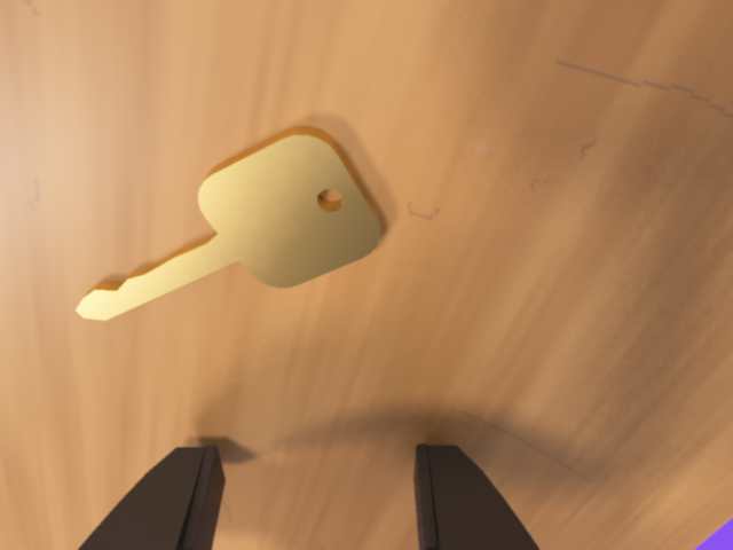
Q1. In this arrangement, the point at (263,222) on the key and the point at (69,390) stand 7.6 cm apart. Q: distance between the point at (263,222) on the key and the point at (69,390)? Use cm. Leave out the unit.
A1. 7.6

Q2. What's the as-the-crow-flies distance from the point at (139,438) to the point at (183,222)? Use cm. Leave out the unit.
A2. 7.3

